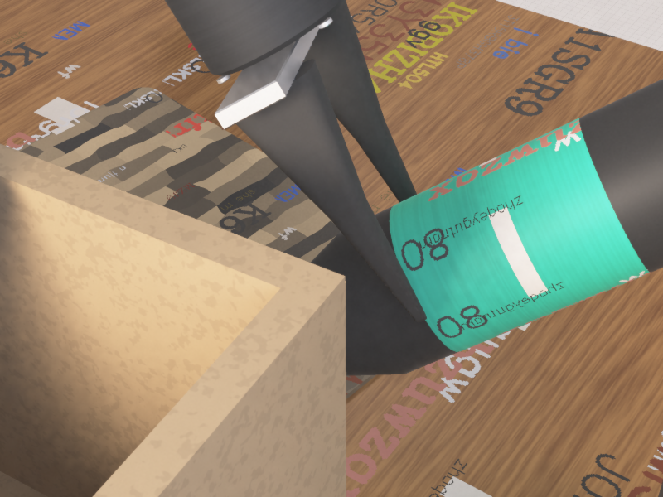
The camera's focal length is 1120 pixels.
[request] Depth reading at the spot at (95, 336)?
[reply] 35.4 cm
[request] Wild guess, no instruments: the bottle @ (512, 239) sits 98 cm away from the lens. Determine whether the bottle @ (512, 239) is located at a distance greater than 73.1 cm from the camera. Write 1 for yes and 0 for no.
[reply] 0
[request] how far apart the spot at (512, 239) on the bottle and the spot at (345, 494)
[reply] 10.2 cm
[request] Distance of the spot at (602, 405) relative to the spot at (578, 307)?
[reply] 6.1 cm
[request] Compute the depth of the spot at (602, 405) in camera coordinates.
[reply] 48.5 cm
